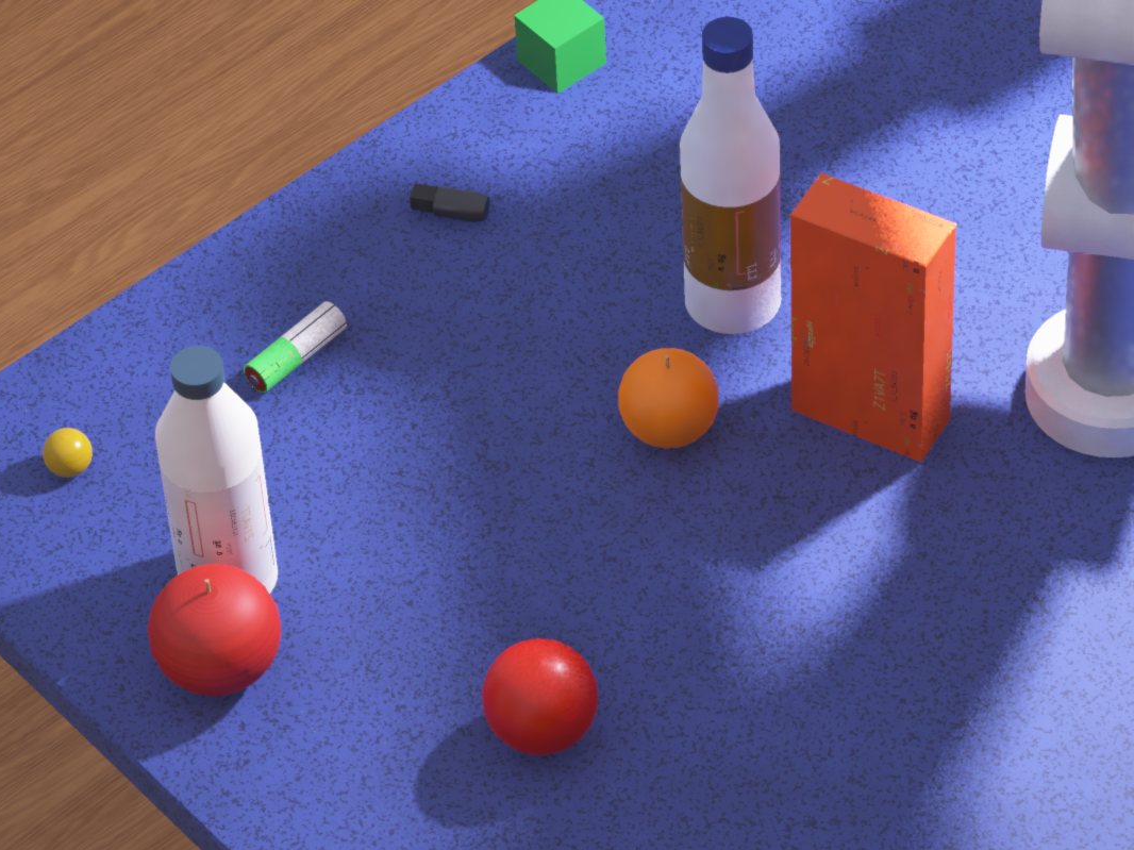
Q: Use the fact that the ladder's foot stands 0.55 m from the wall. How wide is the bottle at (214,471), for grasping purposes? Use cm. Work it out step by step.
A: Distance from the camera ≈ 275.6 cm
Opposite edges: (162, 479), (262, 465)
Apparent size = √((262 - 162)² + (479 - 465)²) = 101 px
Focal length ≈ 4770 px
True size = distance from the camera · apparent size / focal length = 275.6 · 101 / 4770 = 5.8 cm
